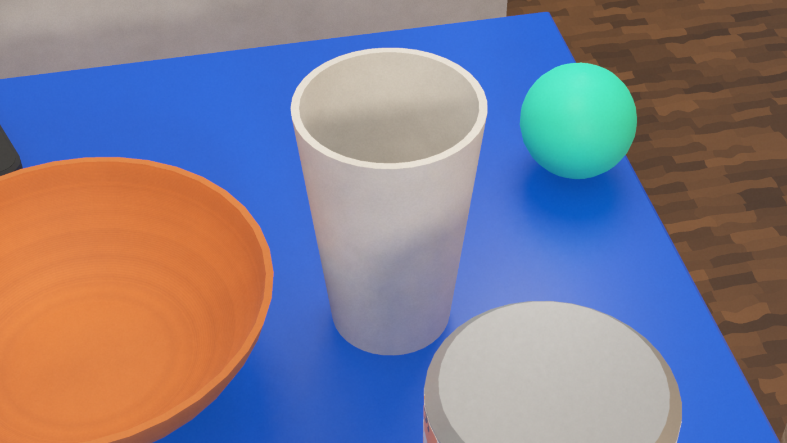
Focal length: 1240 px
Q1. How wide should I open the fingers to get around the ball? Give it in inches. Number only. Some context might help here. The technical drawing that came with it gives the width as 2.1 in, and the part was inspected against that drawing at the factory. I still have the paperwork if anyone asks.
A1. 2.1

